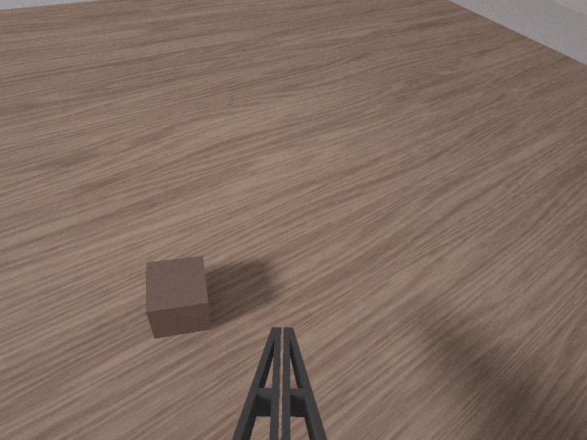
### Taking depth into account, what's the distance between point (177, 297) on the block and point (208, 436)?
6.5 cm

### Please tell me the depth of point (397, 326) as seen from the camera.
22.5 cm

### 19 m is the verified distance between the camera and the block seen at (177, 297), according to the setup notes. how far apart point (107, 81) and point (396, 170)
27.8 cm

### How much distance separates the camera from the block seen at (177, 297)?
Roughly 18.8 cm. The 19 m figure must have the wrong number or unit.

